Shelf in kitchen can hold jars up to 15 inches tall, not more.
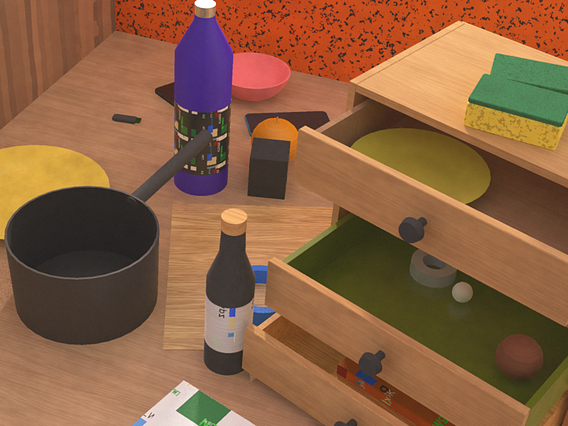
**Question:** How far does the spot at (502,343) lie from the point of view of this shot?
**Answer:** about 42.6 inches

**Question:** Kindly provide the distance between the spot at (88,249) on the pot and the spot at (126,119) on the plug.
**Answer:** about 14.4 inches

